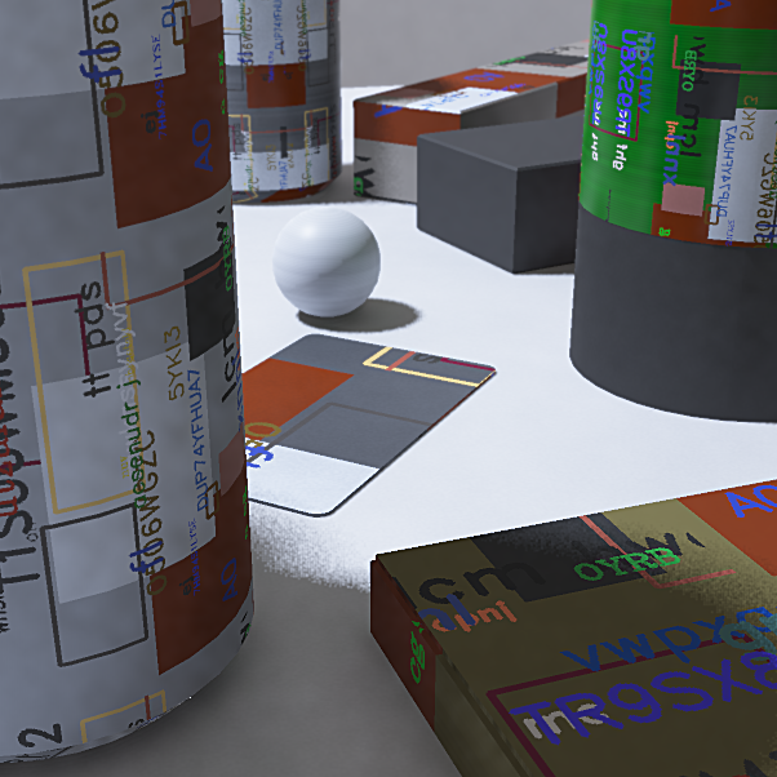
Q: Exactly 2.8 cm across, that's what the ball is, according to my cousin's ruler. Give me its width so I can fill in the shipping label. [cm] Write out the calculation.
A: Actual size = 2.8 cm (given)
So the width is 2.8 cm.
